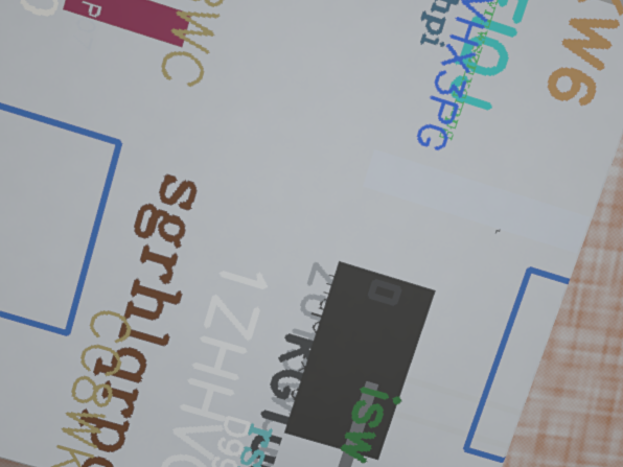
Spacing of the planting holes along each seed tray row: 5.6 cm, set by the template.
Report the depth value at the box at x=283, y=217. 12.5 cm
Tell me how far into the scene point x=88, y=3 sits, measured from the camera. 12 cm
